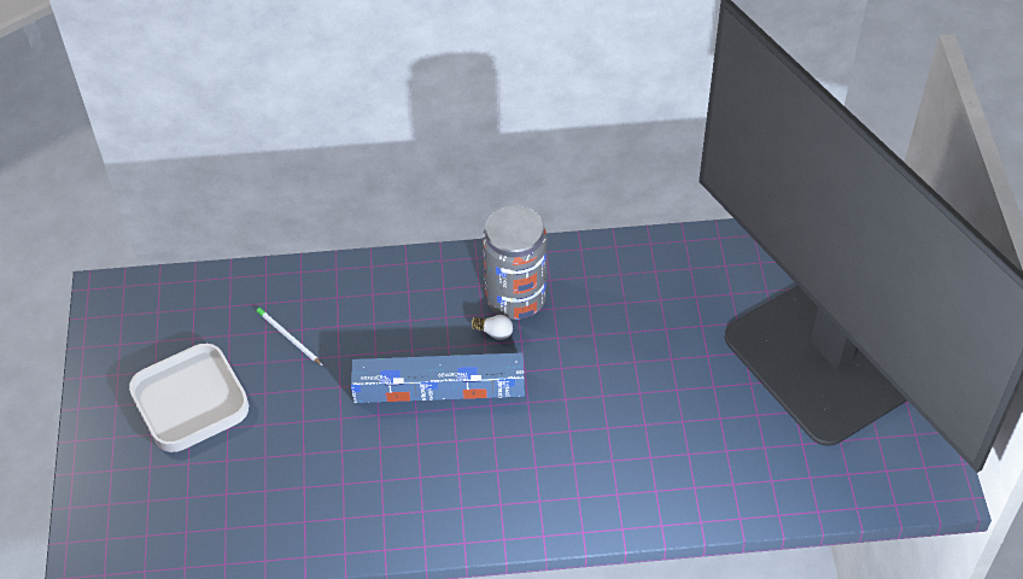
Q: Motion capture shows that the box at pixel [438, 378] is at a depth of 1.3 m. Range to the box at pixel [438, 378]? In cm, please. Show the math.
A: Depth: about 130.0 cm (your figure)
There's nothing to calculate: the depth is 130.0 cm.
